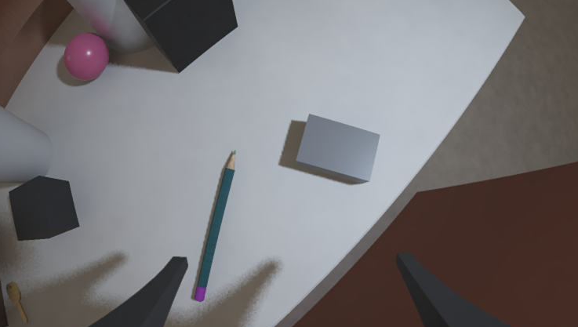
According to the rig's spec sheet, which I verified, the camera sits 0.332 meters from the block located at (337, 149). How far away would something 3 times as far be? 0.996 meters
